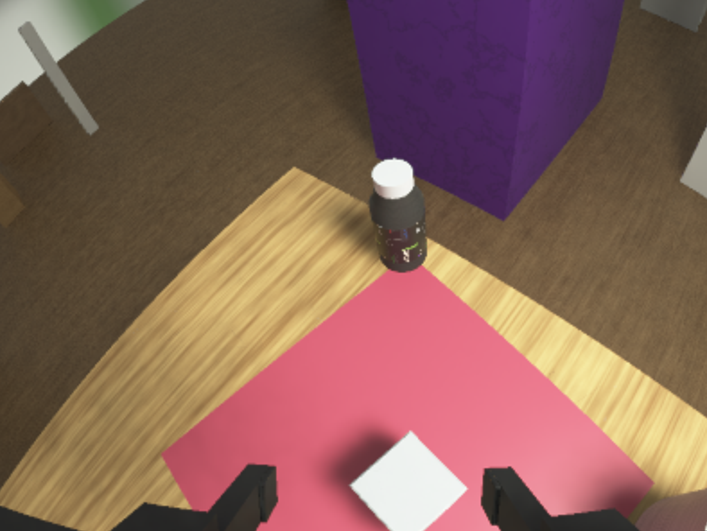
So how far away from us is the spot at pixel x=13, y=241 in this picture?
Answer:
The scene depth at the spot at pixel x=13, y=241 is 1738 mm.
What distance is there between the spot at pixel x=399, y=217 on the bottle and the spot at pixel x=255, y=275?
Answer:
Between the spot at pixel x=399, y=217 on the bottle and the spot at pixel x=255, y=275, the distance is 165 mm.
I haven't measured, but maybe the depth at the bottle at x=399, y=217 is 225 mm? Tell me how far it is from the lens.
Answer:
The depth of the bottle at x=399, y=217 is 336 mm.
